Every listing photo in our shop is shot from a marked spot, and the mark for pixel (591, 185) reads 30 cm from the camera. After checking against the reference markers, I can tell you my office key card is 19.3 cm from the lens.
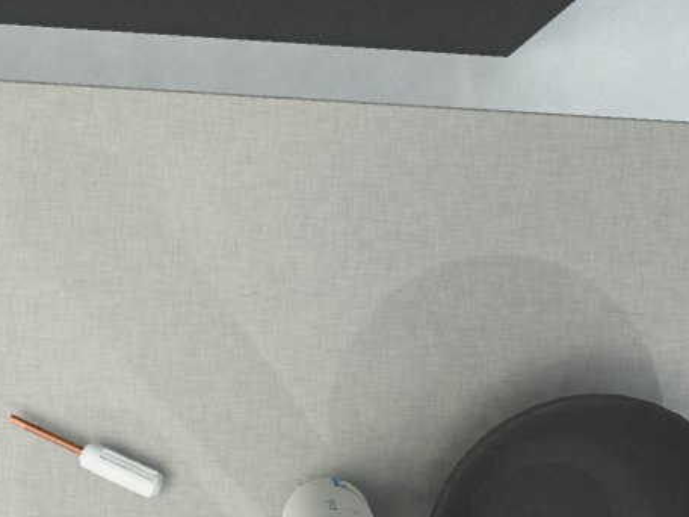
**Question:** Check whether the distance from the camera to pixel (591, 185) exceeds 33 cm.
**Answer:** No.

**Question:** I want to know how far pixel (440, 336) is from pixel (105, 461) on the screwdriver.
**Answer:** 16.5 cm.

